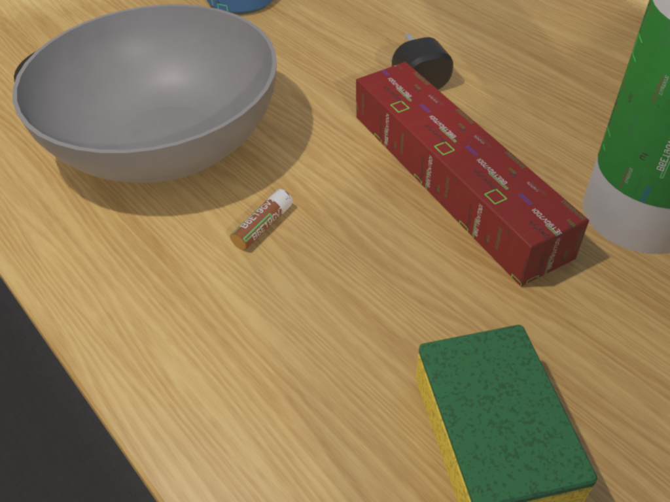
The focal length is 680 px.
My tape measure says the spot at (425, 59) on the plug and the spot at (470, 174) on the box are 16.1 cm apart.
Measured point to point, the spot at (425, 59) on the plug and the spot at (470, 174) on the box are 16.1 cm apart.
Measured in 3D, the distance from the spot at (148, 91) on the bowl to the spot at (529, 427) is 46.3 cm.
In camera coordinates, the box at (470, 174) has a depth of 50.3 cm.
